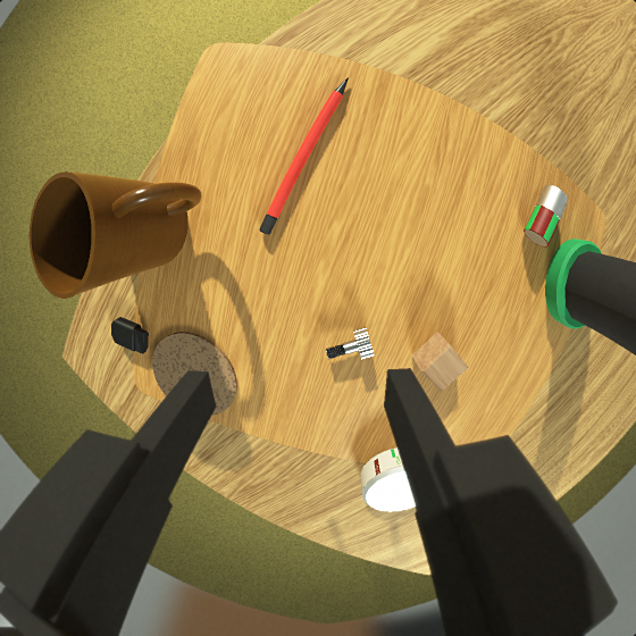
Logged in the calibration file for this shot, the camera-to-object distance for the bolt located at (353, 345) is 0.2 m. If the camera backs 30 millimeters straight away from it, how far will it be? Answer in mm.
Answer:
230 millimeters
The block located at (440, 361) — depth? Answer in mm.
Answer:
about 187 millimeters
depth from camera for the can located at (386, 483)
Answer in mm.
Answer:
about 225 millimeters
